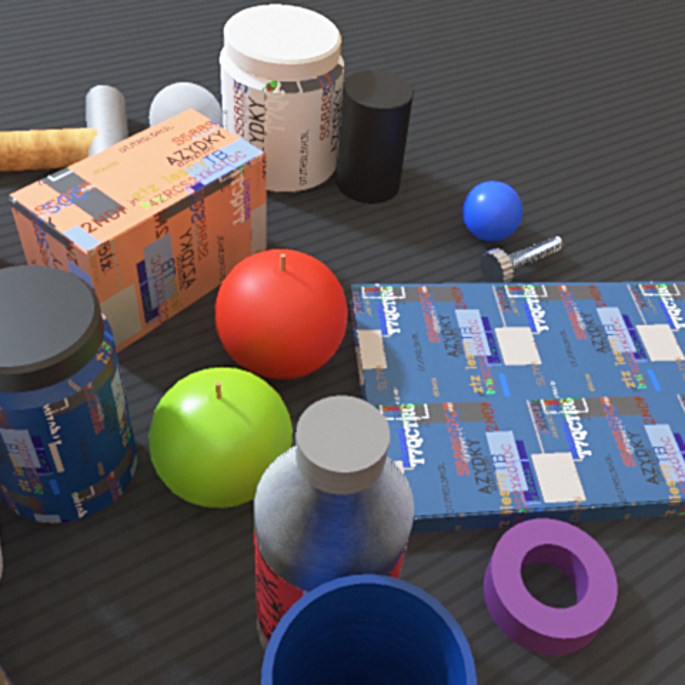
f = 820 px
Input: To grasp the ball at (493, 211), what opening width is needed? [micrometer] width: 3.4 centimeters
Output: 3.4 centimeters
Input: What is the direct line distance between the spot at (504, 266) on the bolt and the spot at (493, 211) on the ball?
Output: Roughly 3.7 centimeters
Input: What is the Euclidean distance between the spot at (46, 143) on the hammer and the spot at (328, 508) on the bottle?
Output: Roughly 34.6 centimeters
